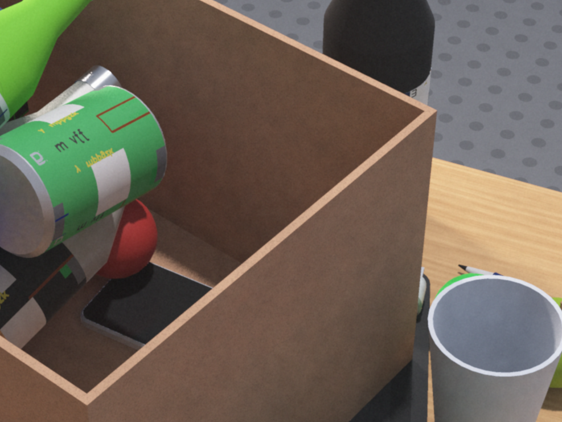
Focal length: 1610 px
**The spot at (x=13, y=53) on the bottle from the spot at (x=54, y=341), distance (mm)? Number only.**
231

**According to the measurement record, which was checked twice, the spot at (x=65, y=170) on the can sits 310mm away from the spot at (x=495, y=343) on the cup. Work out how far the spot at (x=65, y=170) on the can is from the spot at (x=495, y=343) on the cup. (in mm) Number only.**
310

